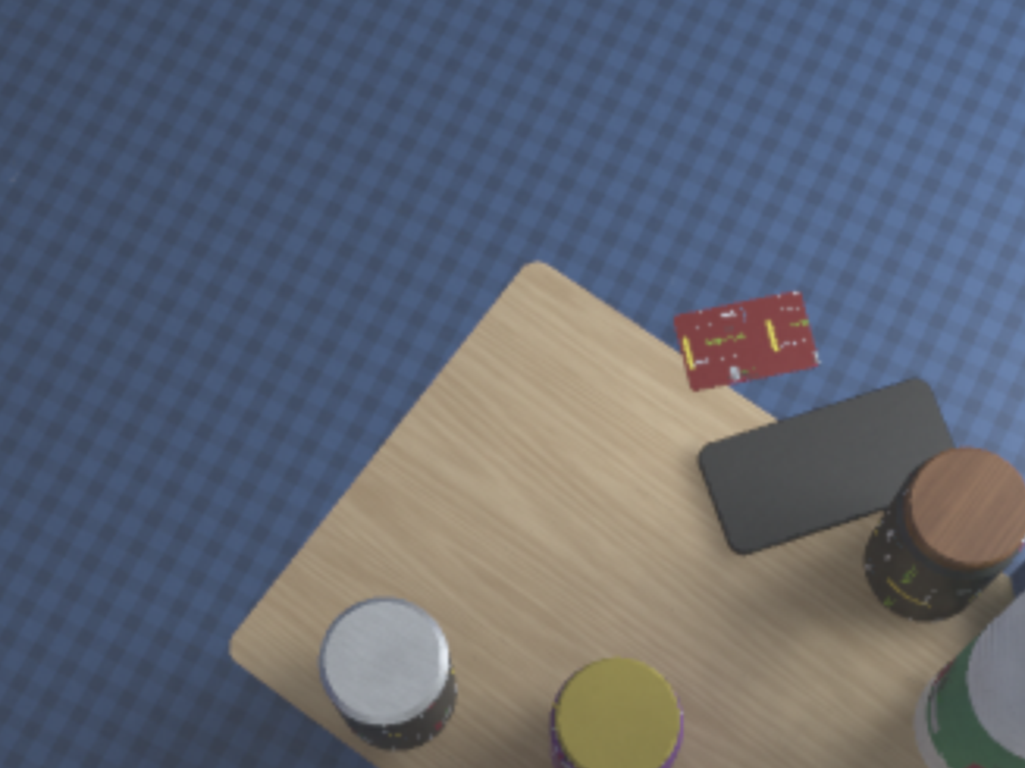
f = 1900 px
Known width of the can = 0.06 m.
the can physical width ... 0.06 m.
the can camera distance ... 0.91 m.
